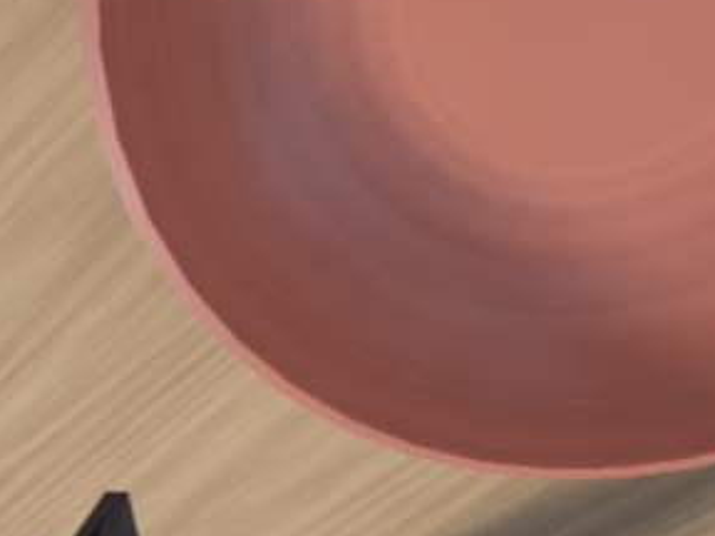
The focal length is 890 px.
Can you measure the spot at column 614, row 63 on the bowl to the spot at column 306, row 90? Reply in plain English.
Measured point to point, the spot at column 614, row 63 on the bowl and the spot at column 306, row 90 are 63 millimetres apart.
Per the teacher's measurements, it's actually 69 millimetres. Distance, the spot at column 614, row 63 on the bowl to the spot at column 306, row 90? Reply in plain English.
Between the spot at column 614, row 63 on the bowl and the spot at column 306, row 90, the distance is 69 millimetres.
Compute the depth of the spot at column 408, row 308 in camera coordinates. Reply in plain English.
Along the camera's viewing axis, the spot at column 408, row 308 is 215 millimetres out.
